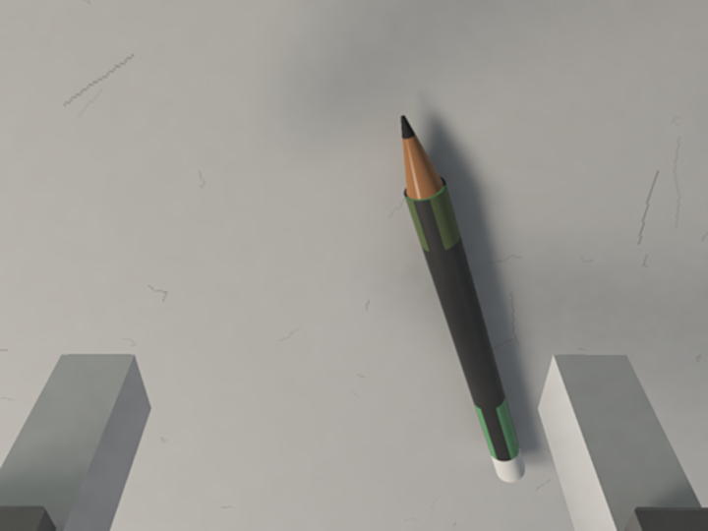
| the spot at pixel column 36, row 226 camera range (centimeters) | 14.1 |
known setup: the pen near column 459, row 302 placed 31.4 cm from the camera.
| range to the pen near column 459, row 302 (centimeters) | 31.4 |
